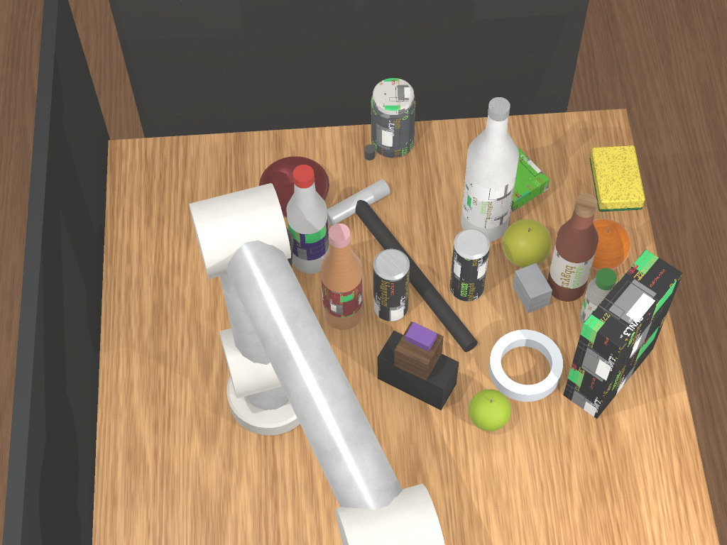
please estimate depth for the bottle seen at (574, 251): 1.88 m
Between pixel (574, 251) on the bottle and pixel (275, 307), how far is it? 0.55 m
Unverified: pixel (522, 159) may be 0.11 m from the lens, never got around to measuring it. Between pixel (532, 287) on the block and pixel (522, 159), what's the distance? 0.25 m
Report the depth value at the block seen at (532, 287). 1.96 m
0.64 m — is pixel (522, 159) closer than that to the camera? no
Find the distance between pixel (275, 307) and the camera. 1.53 m
